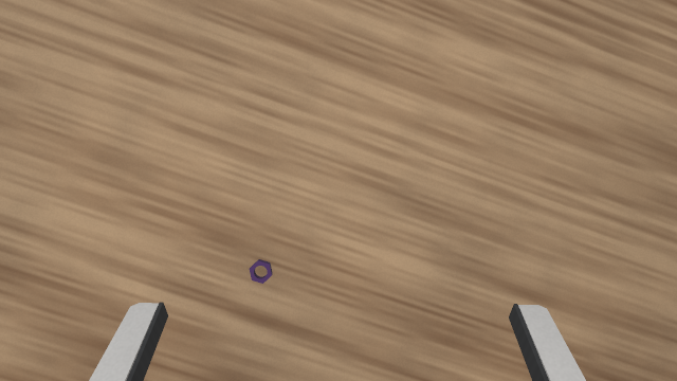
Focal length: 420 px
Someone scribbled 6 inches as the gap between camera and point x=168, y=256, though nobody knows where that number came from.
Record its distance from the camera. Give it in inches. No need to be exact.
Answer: 8 inches
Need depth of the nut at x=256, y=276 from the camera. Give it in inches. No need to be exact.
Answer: 8 inches
